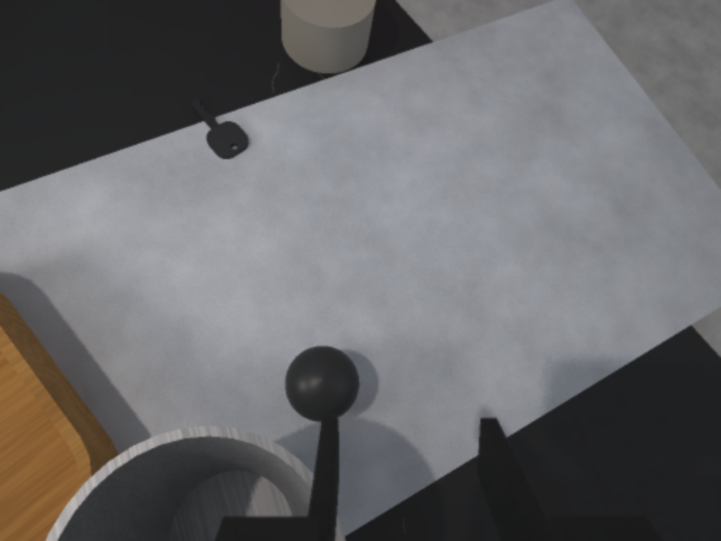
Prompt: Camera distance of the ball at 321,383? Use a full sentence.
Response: Along the camera's viewing axis, the ball at 321,383 is 22.3 cm out.

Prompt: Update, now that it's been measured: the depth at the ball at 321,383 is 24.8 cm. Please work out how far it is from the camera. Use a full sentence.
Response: The distance from the camera to the ball at 321,383 is 24.8 cm.

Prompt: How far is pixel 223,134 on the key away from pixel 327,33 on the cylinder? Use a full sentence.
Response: In the real scene, pixel 223,134 on the key and pixel 327,33 on the cylinder are separated by 9.3 cm, point to point.

